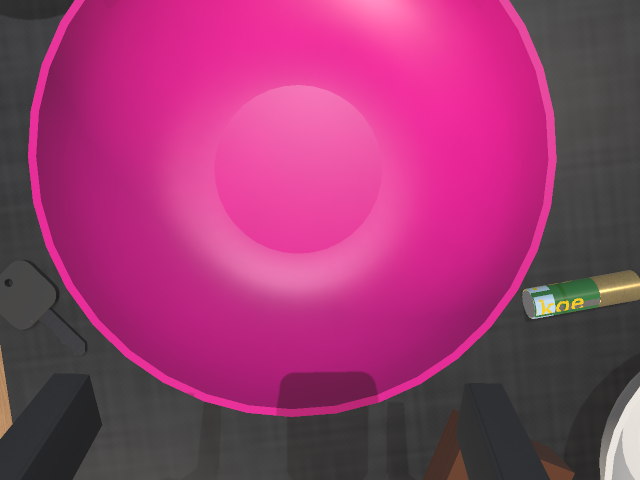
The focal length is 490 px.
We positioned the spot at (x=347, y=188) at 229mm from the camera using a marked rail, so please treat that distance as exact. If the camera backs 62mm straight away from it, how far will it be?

291mm

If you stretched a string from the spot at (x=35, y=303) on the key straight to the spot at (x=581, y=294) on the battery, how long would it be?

255mm

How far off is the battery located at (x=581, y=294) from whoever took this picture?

222mm

